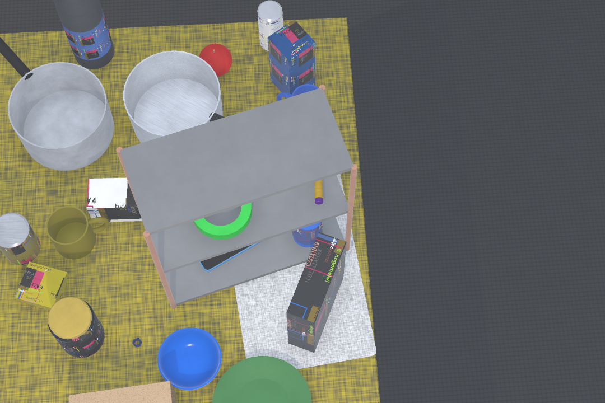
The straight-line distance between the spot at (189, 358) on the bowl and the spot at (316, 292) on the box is 0.3 metres.
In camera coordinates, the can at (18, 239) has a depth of 2.2 metres.
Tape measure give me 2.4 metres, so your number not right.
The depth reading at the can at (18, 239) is 2.4 metres.
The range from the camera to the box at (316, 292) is 2.3 metres.
